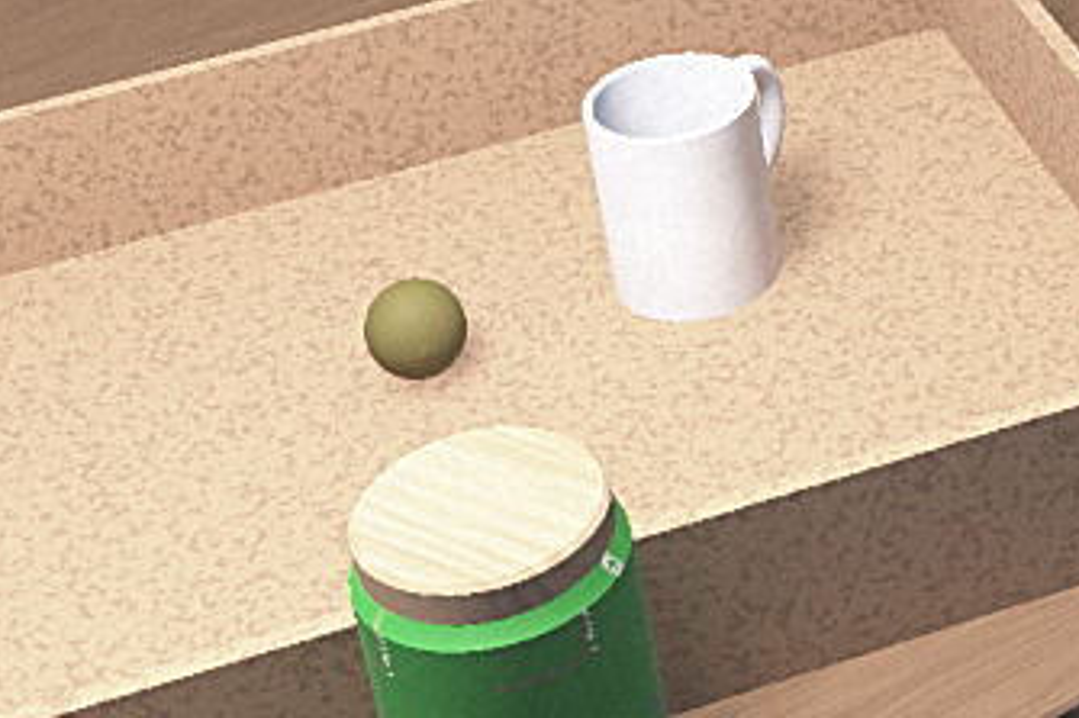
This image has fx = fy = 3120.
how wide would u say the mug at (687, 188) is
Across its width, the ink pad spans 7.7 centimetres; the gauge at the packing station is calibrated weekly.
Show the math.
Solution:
Depth ≈ 122.9 cm
Opposite edges: (597, 188), (768, 188)
Apparent span = 768 − 597 = 171 px
Real span = depth × apparent span ÷ focal length = 122.9 × 171 ÷ 3120 = 6.7 cm
